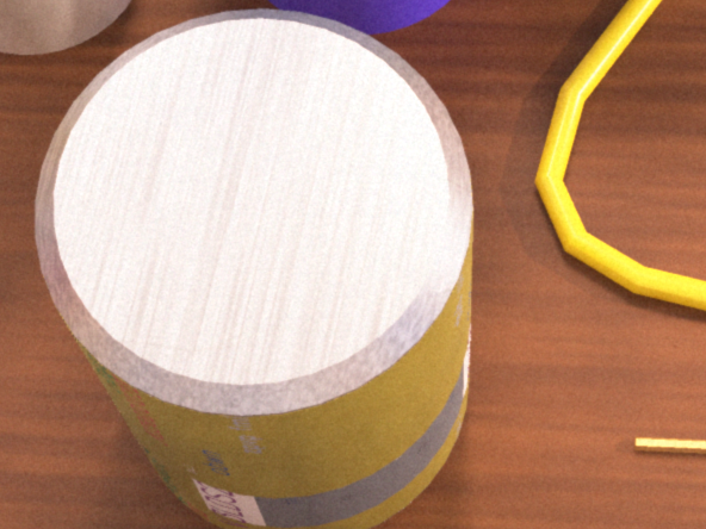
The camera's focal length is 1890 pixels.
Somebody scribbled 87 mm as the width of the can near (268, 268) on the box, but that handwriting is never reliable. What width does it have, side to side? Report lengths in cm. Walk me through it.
Depth ≈ 31.8 cm
Edges: (100, 380), (465, 157)
Size in pixels = √((465 - 100)² + (380 - 157)²) = 428 px
Actual size = depth · size in pixels / focal length = 31.8 · 428 / 1890 = 7.2 cm
